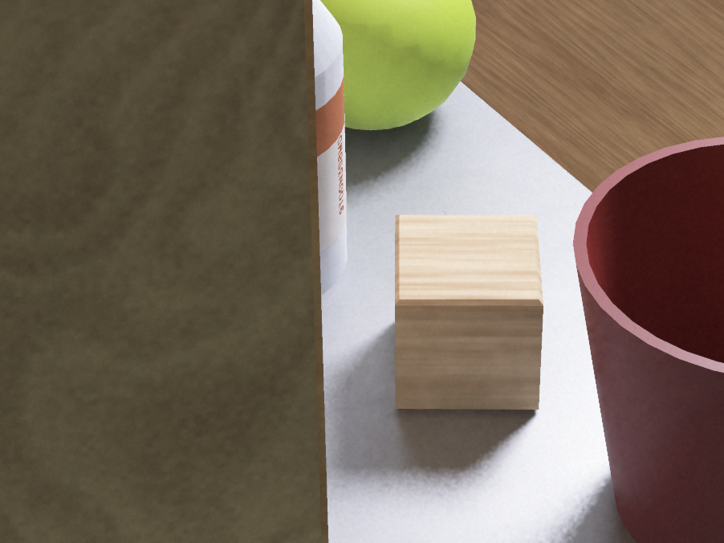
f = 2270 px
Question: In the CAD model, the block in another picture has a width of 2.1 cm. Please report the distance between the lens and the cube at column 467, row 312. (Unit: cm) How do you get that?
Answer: Actual span ≈ 3.7 cm
Edge pixels: (395, 312), (543, 312)
Span in the image = 543 − 395 = 148 px
Depth = focal length × actual span ÷ span in the image = 2270 × 3.7 ÷ 148 = 56.8 cm
